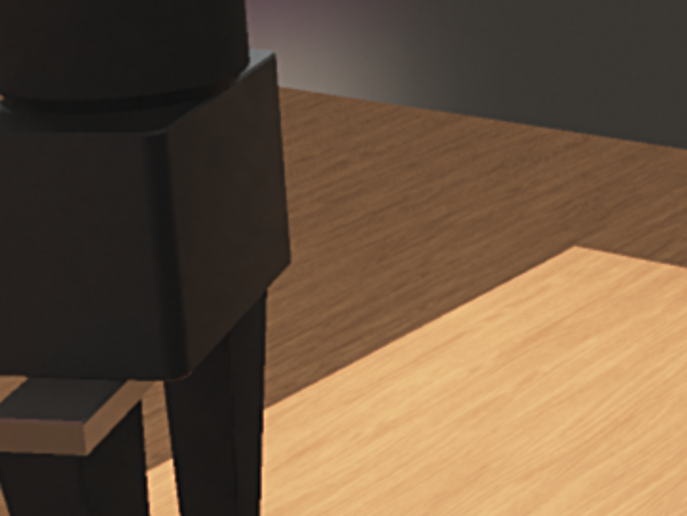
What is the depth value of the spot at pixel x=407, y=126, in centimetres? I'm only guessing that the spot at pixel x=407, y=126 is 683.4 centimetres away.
537.6 centimetres

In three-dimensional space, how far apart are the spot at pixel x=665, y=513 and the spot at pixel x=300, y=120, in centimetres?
436.1 centimetres

